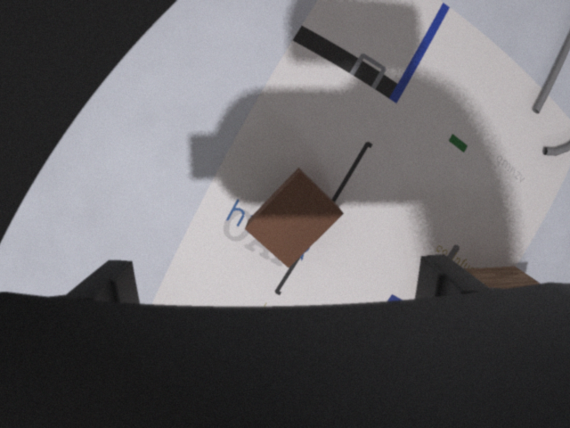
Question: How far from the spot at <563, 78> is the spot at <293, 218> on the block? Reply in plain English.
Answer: From the spot at <293, 218> on the block to the spot at <563, 78> it is 265 mm.

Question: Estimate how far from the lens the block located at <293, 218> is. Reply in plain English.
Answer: The distance from the camera to the block located at <293, 218> is 221 mm.

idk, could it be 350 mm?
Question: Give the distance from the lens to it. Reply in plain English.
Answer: The distance from the camera to the block located at <293, 218> is 221 mm.

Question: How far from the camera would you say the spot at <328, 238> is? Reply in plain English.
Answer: The spot at <328, 238> has a depth from the camera of 249 mm.

